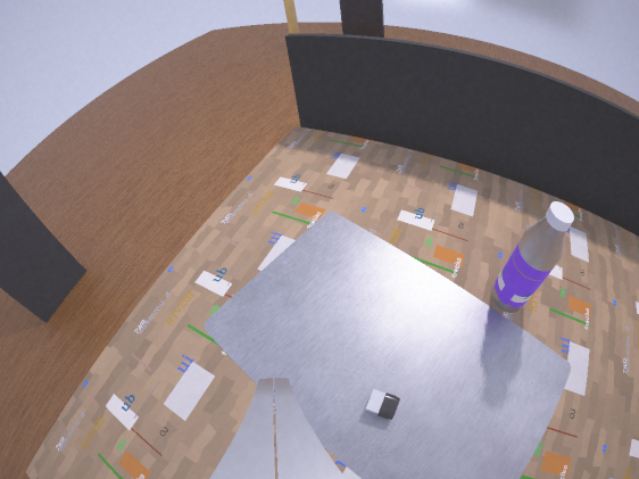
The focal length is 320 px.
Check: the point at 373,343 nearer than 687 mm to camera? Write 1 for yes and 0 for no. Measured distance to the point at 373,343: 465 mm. 1
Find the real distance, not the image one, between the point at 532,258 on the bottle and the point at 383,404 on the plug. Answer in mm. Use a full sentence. Taking depth into account, the point at 532,258 on the bottle and the point at 383,404 on the plug are 285 mm apart.
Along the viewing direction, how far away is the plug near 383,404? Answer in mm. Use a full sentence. Seen from the camera, the plug near 383,404 lies at a depth of 383 mm.
